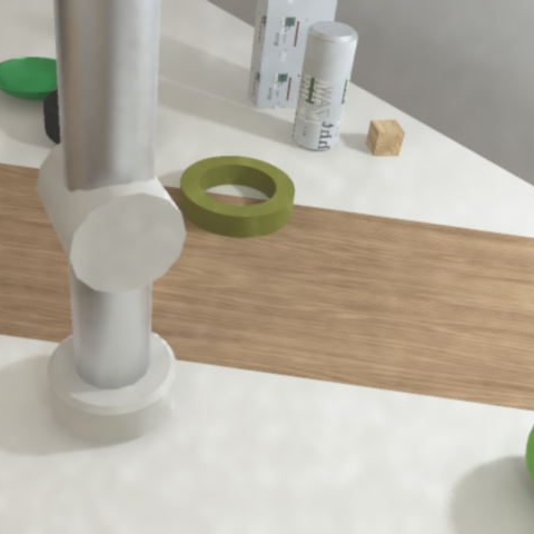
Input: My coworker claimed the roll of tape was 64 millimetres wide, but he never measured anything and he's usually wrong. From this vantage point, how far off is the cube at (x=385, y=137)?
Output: I'd say 827 millimetres.
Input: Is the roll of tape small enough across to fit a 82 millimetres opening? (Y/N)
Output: N.
